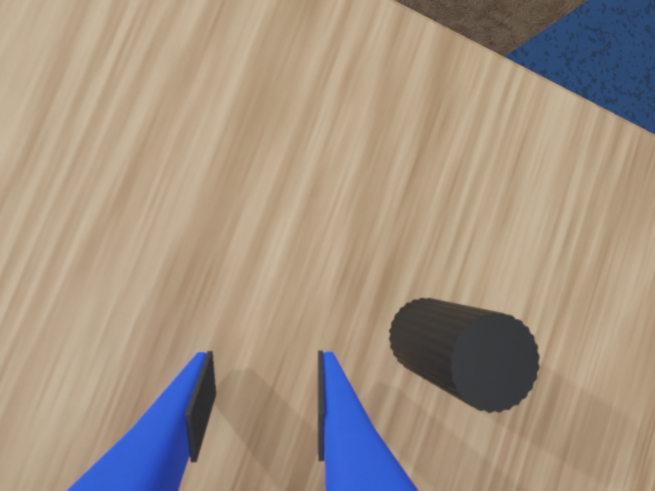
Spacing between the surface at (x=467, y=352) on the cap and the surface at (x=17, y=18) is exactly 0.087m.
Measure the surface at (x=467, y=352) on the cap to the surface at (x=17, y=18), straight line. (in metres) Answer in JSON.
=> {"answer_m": 0.087}
